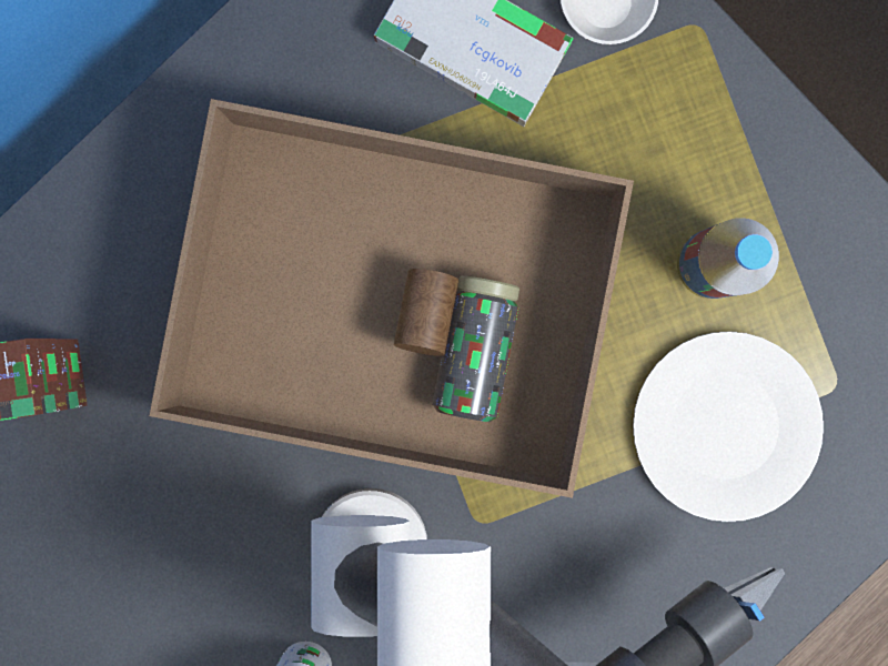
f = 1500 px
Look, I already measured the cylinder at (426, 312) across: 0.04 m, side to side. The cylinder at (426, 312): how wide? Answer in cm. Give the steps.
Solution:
Real size ≈ 4.0 cm (as stated)
There's nothing to calculate: the width is 4.0 cm.
